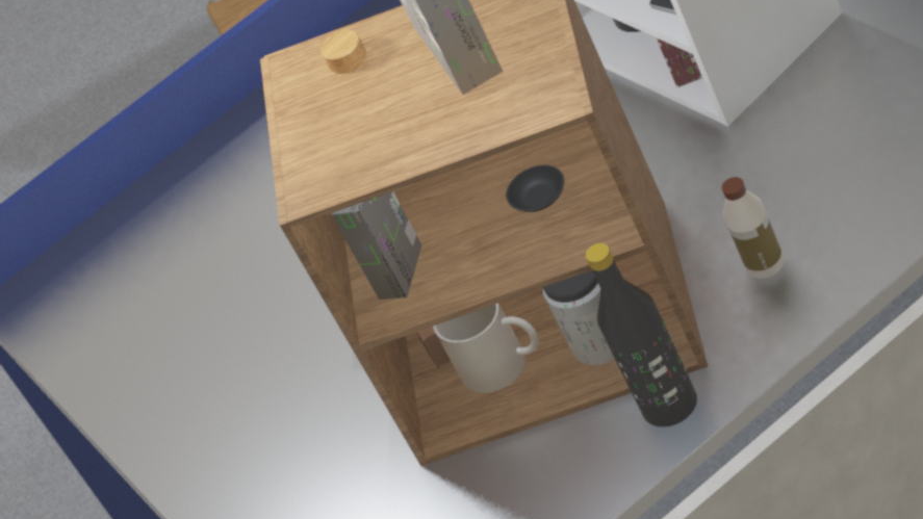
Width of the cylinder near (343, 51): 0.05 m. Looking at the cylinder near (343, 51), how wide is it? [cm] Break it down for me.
Actual size = 5.0 cm (given)
There's nothing to calculate: the width is 5.0 cm.
